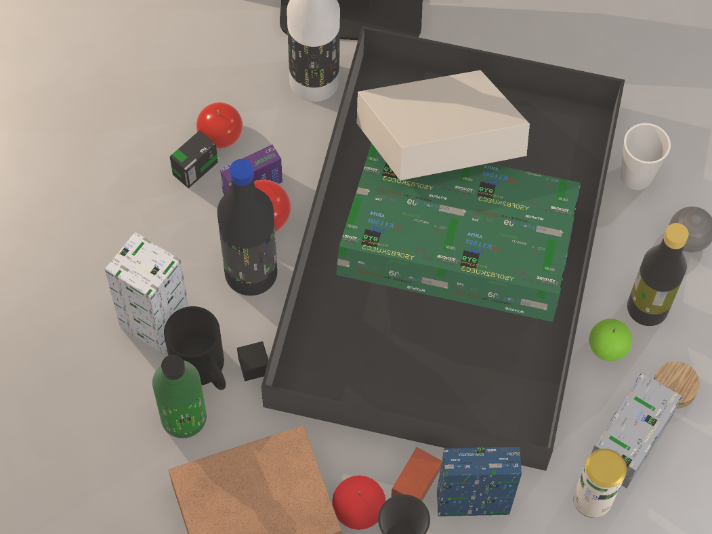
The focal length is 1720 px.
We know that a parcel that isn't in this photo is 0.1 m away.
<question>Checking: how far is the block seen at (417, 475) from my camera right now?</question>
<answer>2.3 m.</answer>
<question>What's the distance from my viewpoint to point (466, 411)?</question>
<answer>2.38 m.</answer>
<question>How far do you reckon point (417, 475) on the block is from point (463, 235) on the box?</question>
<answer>0.34 m.</answer>
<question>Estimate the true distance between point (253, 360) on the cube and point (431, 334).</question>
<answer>0.26 m.</answer>
